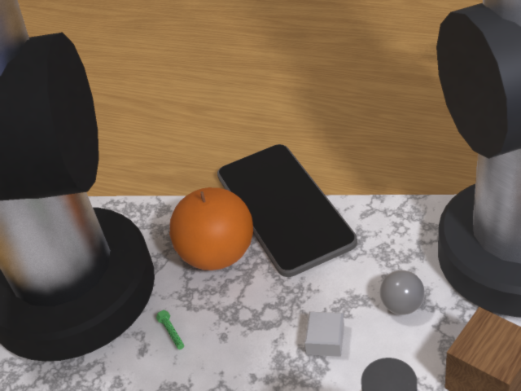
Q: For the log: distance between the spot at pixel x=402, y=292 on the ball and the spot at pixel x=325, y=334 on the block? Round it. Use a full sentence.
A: A straight line from the spot at pixel x=402, y=292 on the ball to the spot at pixel x=325, y=334 on the block would be 7cm long.
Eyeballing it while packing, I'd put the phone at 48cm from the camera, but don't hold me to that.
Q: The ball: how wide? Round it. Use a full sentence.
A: Measured across, the ball comes to 3cm.
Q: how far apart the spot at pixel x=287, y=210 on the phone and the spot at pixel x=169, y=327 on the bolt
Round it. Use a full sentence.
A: Measured point to point, the spot at pixel x=287, y=210 on the phone and the spot at pixel x=169, y=327 on the bolt are 15cm apart.
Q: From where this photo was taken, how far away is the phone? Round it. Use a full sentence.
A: The phone has a depth from the camera of 69cm.
